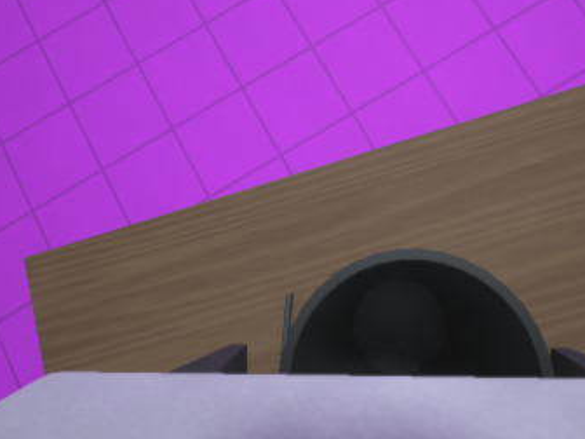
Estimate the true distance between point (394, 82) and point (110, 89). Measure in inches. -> Roughly 6.5in.
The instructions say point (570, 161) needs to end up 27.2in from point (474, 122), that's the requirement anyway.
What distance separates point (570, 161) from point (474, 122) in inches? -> Roughly 2.1in.
